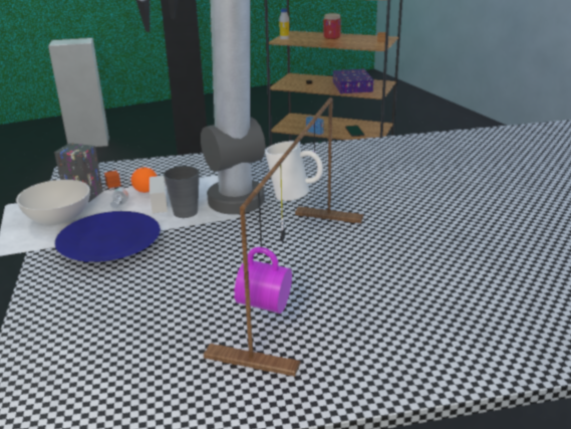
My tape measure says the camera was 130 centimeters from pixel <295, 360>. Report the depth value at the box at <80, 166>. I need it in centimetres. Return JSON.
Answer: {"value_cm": 195.7}
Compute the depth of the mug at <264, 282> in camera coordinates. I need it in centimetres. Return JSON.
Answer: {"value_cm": 128.2}
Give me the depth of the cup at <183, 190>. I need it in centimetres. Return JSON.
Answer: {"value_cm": 184.8}
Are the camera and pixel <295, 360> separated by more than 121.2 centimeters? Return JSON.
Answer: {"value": true}
